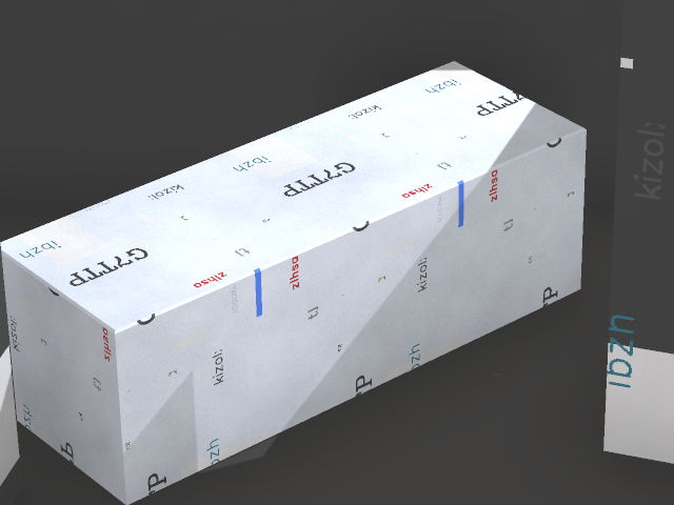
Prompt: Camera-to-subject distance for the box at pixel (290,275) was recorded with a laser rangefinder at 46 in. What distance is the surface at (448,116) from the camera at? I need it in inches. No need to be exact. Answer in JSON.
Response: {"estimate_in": 50}

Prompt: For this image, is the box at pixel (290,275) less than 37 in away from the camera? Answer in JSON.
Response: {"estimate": false}

